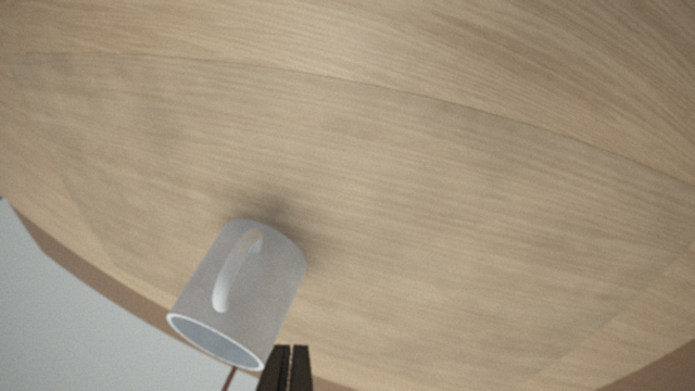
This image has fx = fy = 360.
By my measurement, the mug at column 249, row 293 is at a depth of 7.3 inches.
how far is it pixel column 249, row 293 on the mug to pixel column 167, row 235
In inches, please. 5.2 inches
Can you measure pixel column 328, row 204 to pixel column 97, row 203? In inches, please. 9.9 inches
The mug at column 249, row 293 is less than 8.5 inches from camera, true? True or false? true
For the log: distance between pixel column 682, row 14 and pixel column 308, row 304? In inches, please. 11.5 inches
